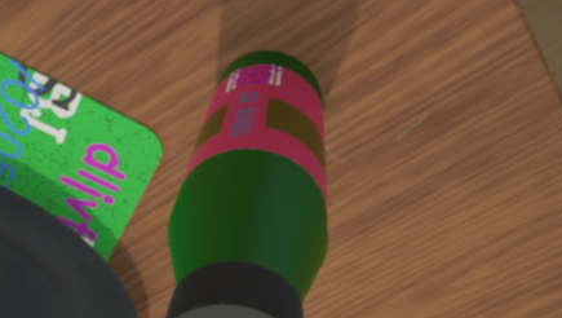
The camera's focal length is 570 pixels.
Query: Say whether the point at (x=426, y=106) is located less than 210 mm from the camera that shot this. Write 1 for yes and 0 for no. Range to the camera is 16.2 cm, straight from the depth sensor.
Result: 1
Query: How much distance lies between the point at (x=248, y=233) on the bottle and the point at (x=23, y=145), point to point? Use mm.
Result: 109 mm
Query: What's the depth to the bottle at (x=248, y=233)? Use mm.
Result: 92 mm
